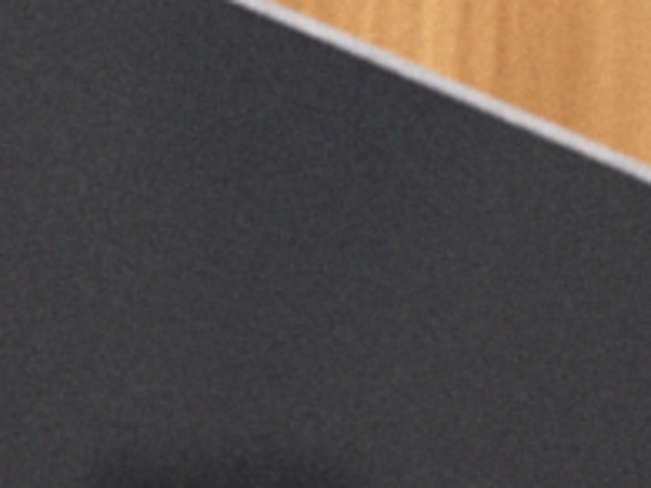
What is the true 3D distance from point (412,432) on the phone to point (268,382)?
Around 1.4 centimeters.

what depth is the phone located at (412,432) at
Around 15 centimeters.

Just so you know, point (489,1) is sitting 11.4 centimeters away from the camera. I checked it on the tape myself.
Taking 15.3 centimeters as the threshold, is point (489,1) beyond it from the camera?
No.

